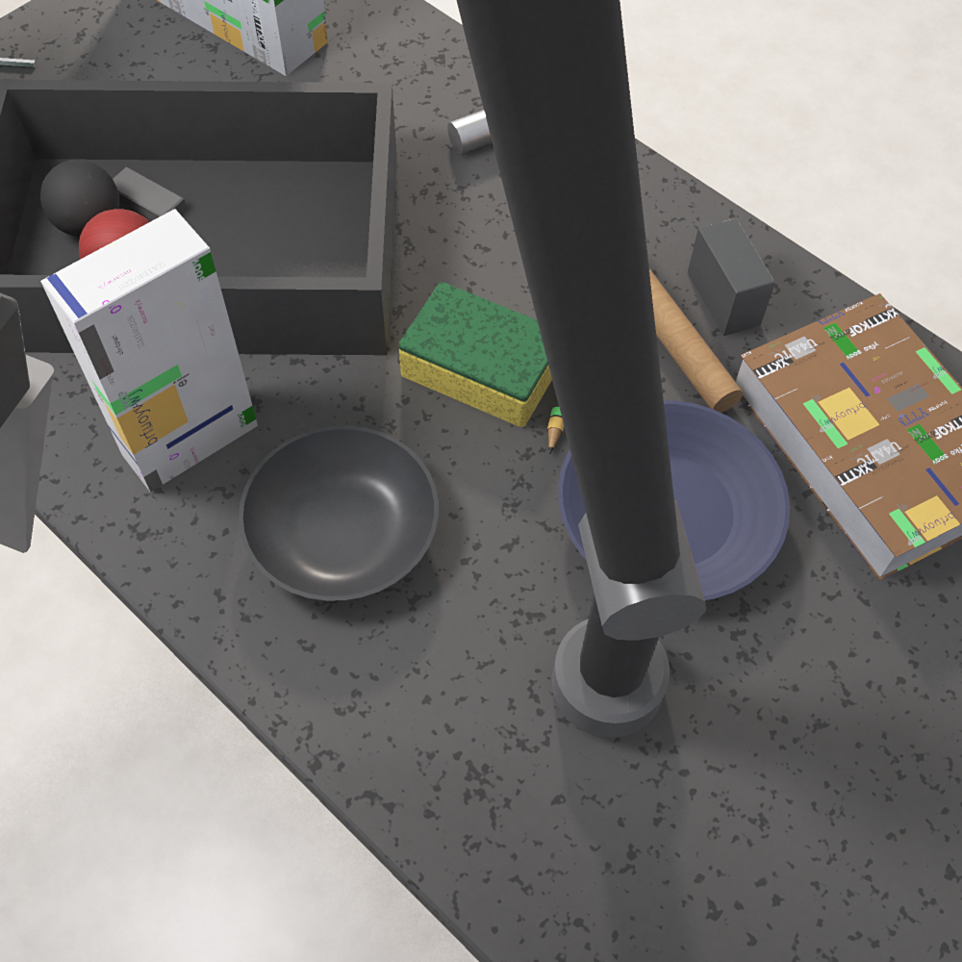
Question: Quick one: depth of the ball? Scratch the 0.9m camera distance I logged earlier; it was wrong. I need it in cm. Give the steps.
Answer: Physical size ~ 5.5 cm
Opposite edges: (46, 216), (107, 172)
Apparent size = sqrt((107 - 46)**2 + (216 - 172)**2) = 75 px
Focal length ~ 1220 px
Distance from the camera = focal length * physical size / apparent size = 1220 * 5.5 / 75 = 89.5 cm
